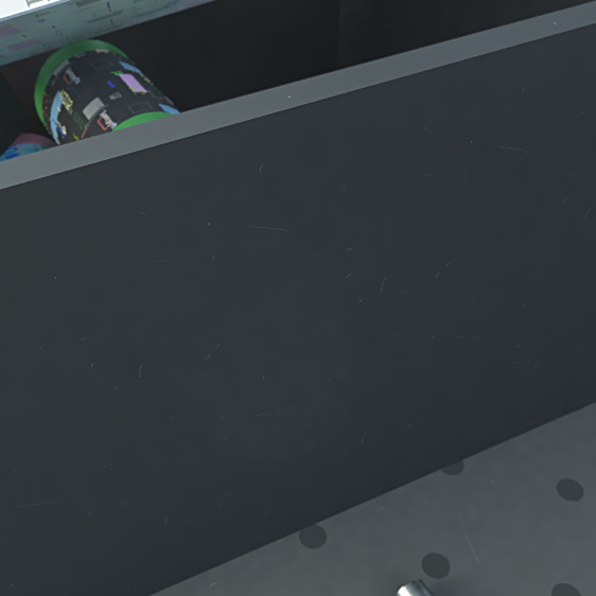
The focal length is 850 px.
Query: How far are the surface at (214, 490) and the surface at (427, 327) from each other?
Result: 4.1 inches
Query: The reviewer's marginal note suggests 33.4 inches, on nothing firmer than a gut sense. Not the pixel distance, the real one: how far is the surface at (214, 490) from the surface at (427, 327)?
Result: 4.1 inches
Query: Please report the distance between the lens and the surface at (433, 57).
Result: 9.7 inches
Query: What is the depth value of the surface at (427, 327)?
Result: 12.8 inches
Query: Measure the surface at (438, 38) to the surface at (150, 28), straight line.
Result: 6.7 inches
